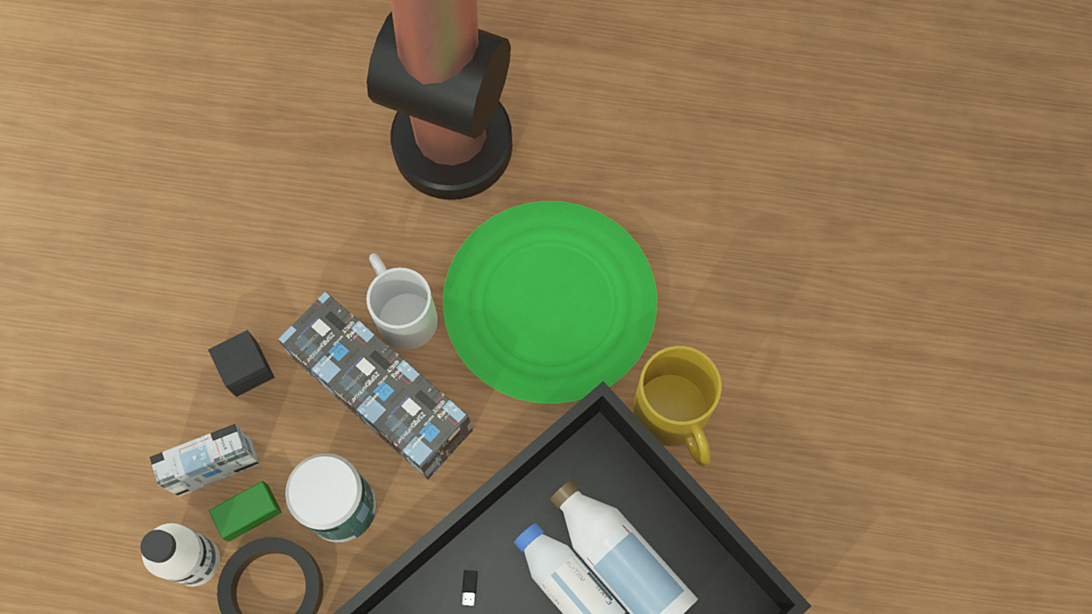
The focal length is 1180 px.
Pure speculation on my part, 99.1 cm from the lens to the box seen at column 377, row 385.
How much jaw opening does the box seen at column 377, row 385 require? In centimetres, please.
7.4

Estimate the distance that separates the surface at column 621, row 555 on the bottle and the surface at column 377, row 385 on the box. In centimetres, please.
30.3

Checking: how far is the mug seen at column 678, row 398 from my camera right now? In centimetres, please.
128.1

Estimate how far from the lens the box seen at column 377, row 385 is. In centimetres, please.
121.9

